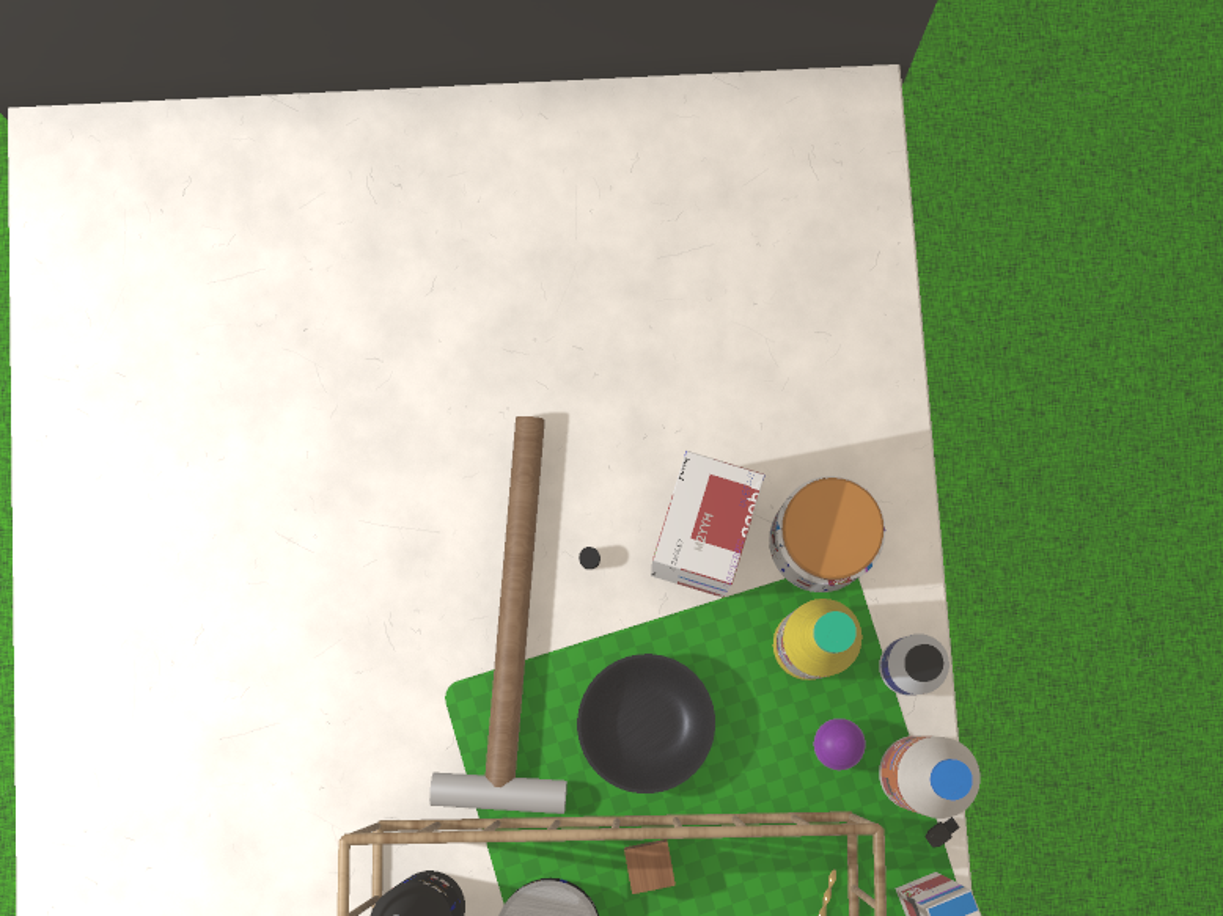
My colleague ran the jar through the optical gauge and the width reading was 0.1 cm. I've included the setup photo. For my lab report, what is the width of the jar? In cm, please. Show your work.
0.1 cm can't be right, so I'll go by the picture.
Distance from the camera ≈ 153.4 cm
Opposite edges: (784, 577), (869, 492)
Size in the image = √((869 - 784)² + (577 - 492)²) = 120 px
Focal length ≈ 1900 px
Real size = distance from the camera · size in the image / focal length = 153.4 · 120 / 1900 = 9.7 cm
